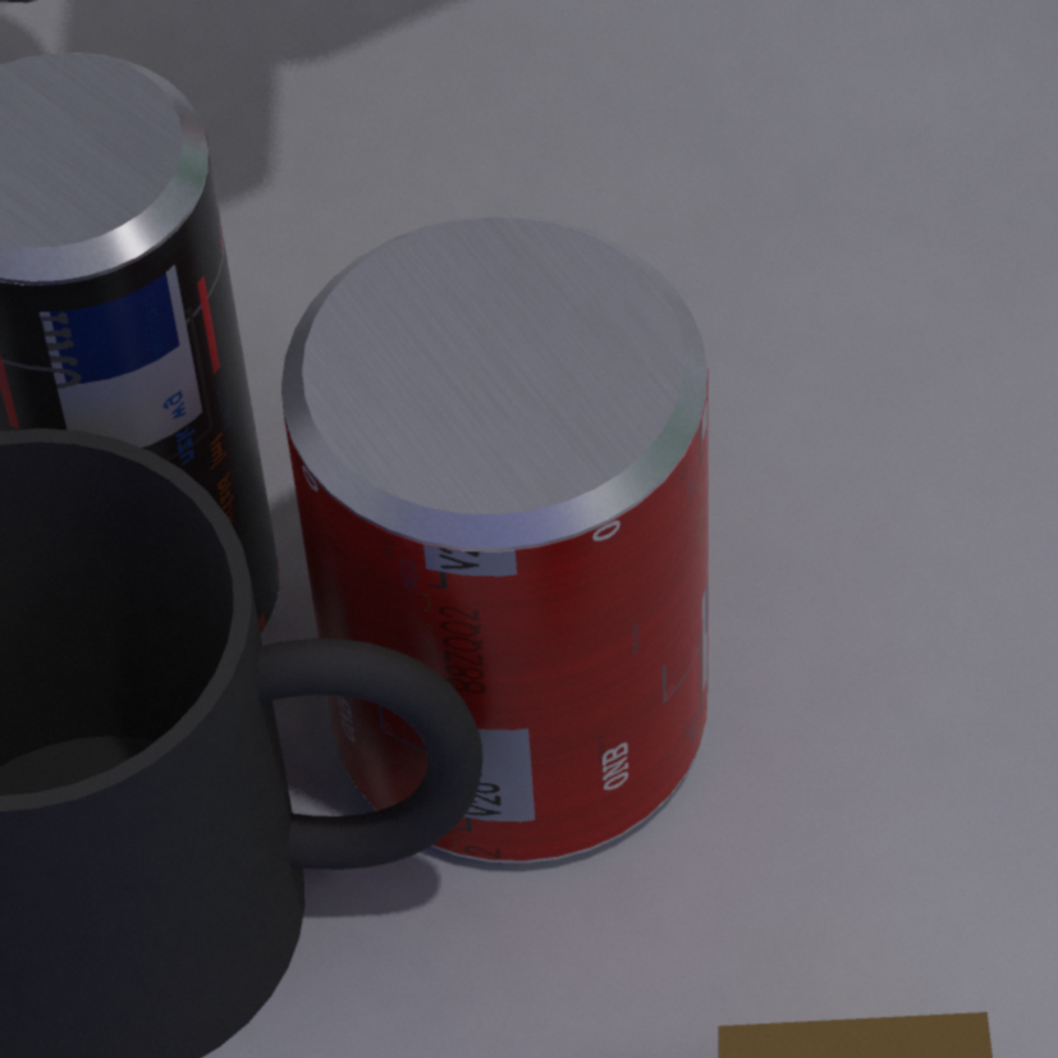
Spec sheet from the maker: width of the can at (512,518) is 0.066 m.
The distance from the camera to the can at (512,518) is 0.548 m.
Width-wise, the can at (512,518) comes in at 0.066 m.
